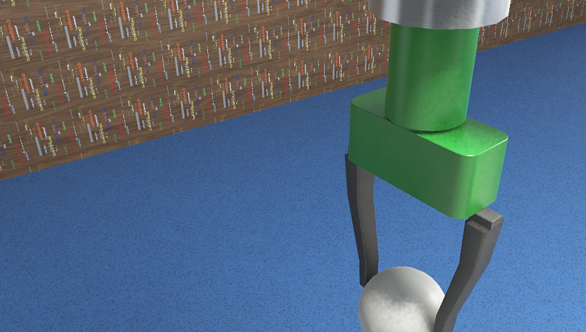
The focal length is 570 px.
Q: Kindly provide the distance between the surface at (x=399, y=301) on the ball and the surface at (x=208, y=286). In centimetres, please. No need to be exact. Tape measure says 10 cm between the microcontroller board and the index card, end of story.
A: 174 cm.
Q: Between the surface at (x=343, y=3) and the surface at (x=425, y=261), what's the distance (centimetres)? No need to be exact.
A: 177 cm.
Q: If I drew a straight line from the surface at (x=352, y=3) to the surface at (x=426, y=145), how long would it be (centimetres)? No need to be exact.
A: 318 cm.
